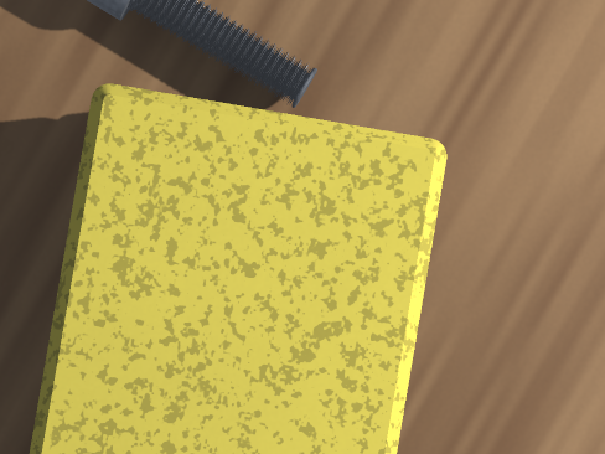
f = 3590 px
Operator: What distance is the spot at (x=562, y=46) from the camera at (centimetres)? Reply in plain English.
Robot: It's 61 centimeters away.
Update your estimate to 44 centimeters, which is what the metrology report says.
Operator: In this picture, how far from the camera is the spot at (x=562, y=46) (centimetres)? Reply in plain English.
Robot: From what you told me, 44 centimeters.
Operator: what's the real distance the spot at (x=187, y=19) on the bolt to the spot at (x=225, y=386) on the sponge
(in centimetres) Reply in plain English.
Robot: It comes to 5 centimeters.
